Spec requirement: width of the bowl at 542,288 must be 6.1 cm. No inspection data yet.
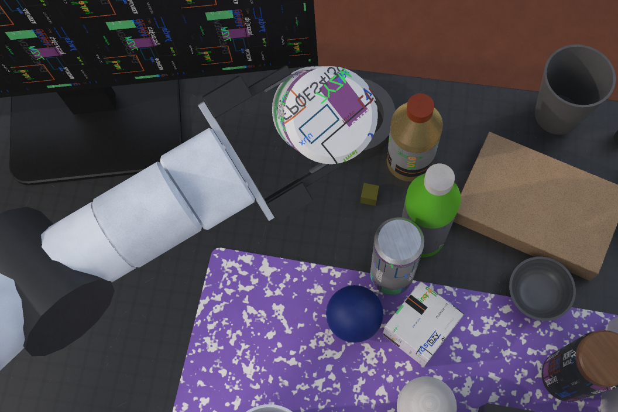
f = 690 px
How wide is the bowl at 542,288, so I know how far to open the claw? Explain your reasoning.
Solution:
Distance ≈ 83.2 cm
Edge pixels: (518, 264), (566, 312)
Size in the image = √((566 - 518)² + (312 - 264)²) = 68 px
Actual size = distance · size in the image / focal length = 83.2 · 68 / 690 = 8.2 cm
